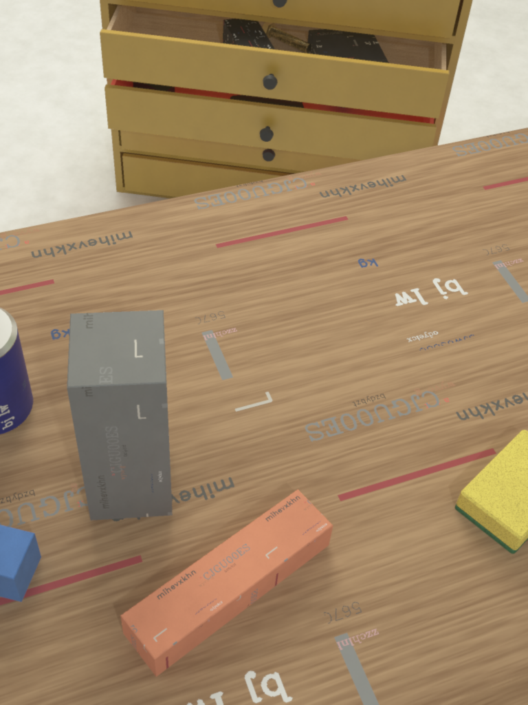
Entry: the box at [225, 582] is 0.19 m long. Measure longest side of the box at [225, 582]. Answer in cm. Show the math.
True span ~ 19.0 cm (as stated)
There's nothing to calculate: the length is 19.0 cm.
